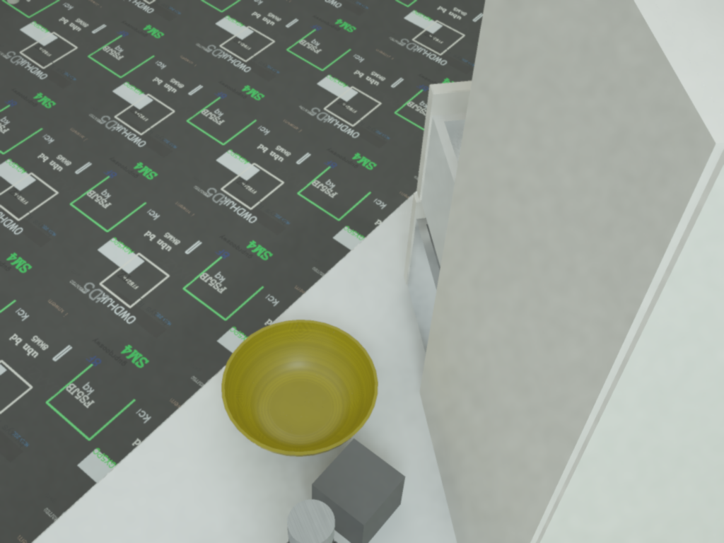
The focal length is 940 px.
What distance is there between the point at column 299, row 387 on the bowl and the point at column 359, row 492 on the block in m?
about 0.153 metres

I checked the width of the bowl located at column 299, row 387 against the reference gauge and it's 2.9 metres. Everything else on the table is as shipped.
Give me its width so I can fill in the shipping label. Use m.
I think there's been a mix-up: it looks like 0.138 metres, not 2.9 metres.

